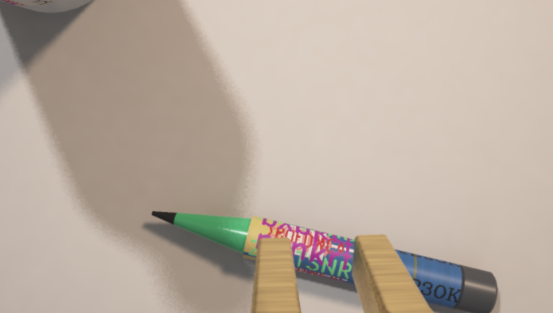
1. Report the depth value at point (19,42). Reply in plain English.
Its depth is about 7.3 inches.
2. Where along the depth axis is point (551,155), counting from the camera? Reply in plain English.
About 6.9 inches from the camera.
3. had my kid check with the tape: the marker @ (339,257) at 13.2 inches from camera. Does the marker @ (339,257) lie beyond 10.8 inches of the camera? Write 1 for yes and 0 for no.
1
